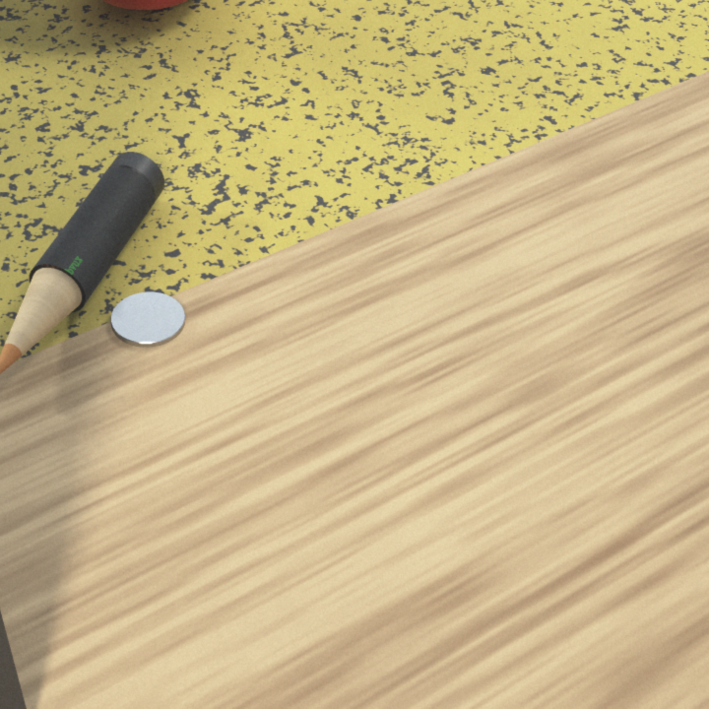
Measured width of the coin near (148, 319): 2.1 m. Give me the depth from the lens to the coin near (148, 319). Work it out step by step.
2.1 m can't be right, so I'll go by the picture.
True size: about 2.1 cm
Edge pixels: (110, 320), (184, 320)
Size in the image = 184 - 110 = 74 px
Focal length: about 1210 px
Distance from the camera = focal length * true size / size in the image = 1210 * 2.1 / 74 = 34.3 cm
